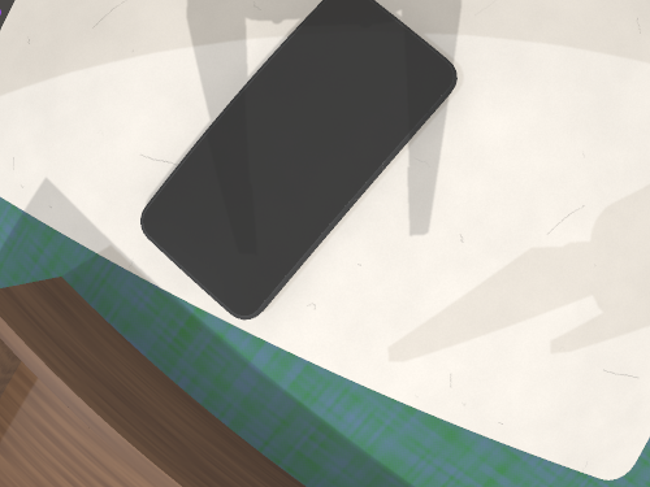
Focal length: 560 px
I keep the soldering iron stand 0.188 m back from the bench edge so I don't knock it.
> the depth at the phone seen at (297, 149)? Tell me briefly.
Approximately 0.225 m.
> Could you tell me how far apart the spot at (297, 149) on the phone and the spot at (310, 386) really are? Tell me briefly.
About 0.102 m, straight-line.
